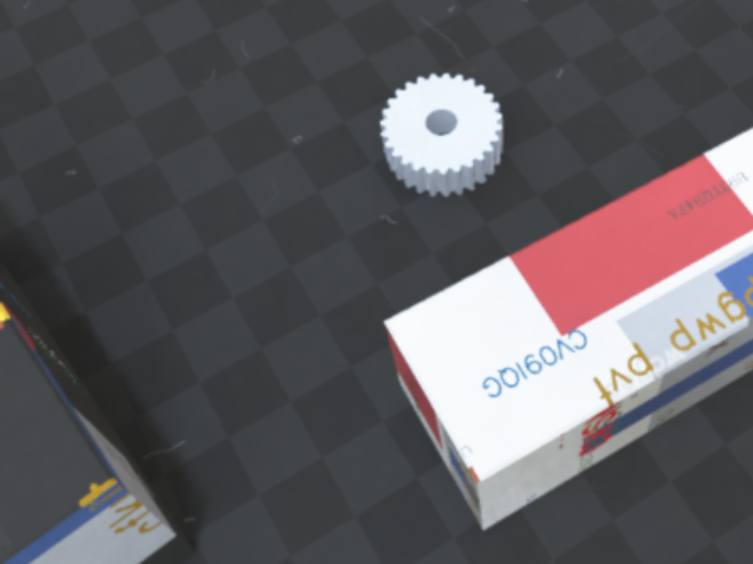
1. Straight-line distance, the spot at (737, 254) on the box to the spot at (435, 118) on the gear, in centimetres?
10.4 centimeters
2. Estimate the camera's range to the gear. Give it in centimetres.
32.3 centimeters
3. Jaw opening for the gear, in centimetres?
3.4 centimeters
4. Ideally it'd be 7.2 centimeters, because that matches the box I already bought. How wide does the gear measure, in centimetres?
3.4 centimeters
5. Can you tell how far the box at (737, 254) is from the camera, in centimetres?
26.4 centimeters
